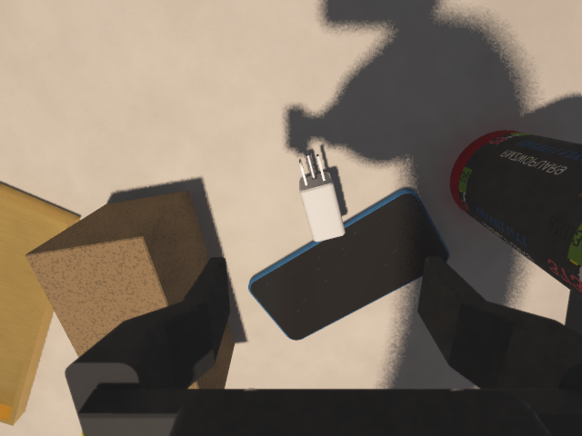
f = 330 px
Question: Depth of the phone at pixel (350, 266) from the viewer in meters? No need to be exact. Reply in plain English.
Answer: Its depth is about 0.28 m.

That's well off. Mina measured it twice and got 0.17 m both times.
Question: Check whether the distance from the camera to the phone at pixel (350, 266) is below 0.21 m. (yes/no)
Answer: yes

